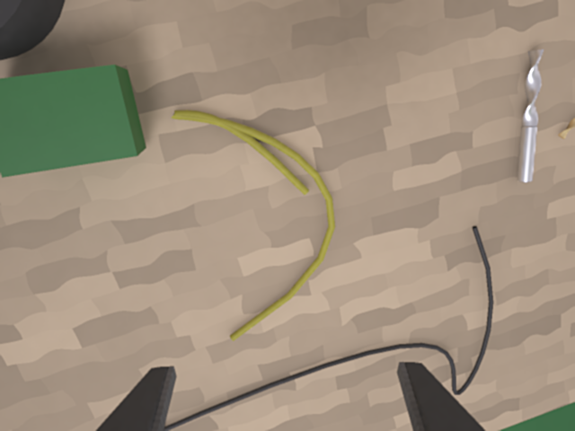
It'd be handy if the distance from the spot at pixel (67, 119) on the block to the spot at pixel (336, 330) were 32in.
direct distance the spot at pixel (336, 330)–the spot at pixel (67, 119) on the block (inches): 9
